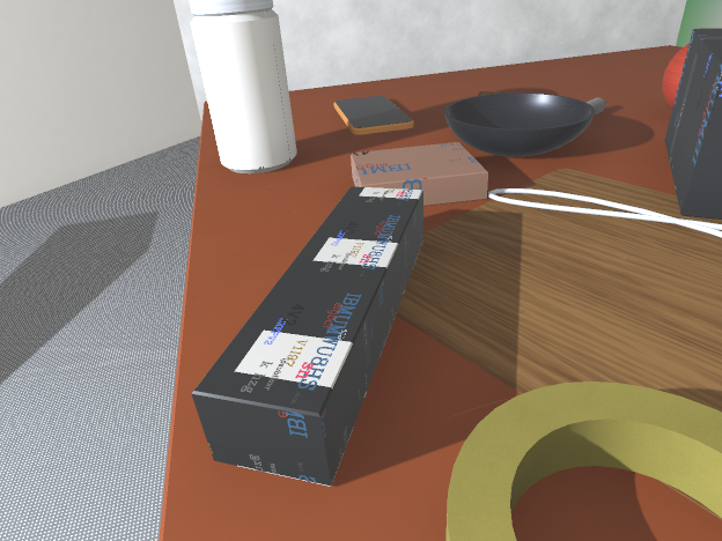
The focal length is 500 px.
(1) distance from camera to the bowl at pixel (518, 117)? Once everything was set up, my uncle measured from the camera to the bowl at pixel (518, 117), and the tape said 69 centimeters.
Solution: 69 centimeters, going by the figure you gave.
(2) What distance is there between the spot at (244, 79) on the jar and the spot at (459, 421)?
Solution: I get 45.2 centimeters.
